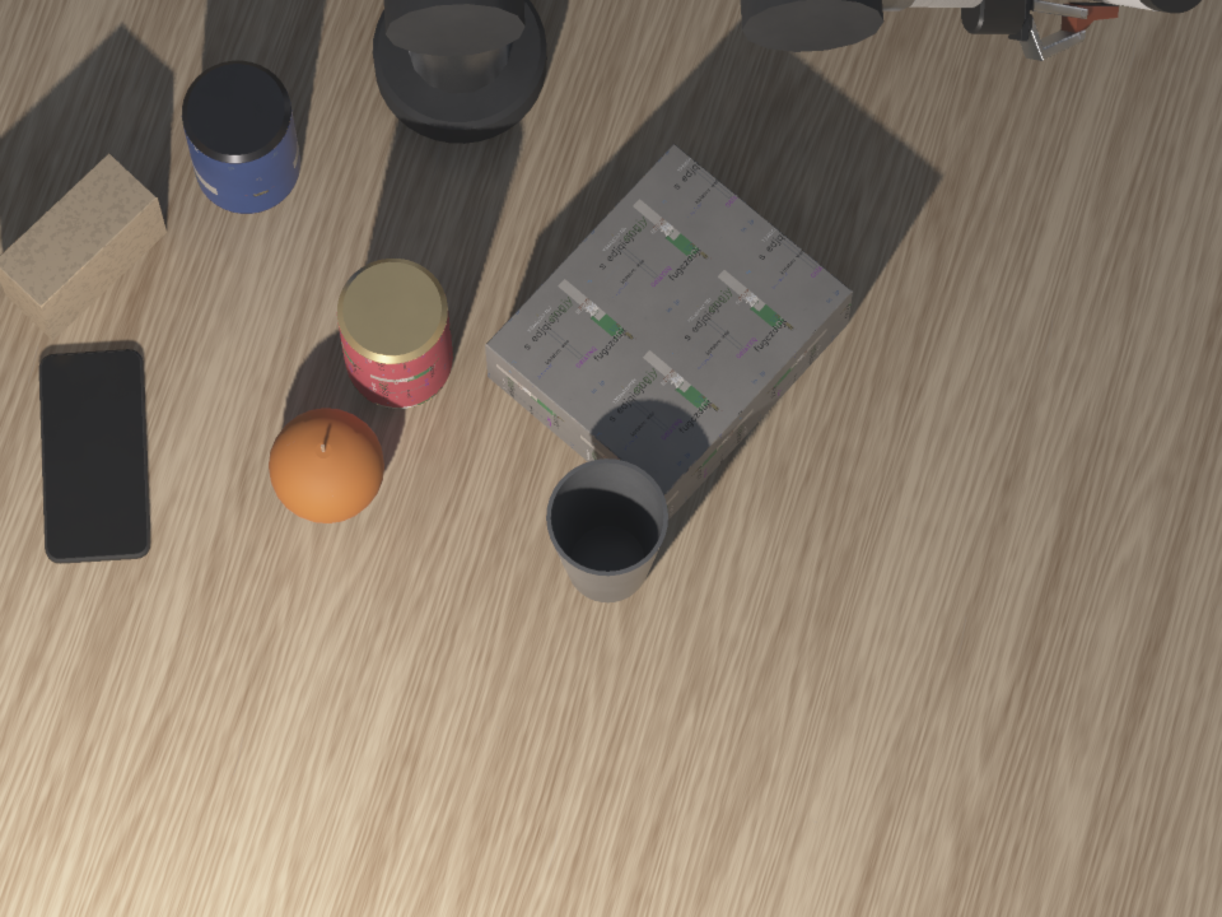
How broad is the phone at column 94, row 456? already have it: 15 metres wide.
15 metres can't be right. It looks like about 0.07 metres.
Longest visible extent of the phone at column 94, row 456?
Around 0.15 metres.
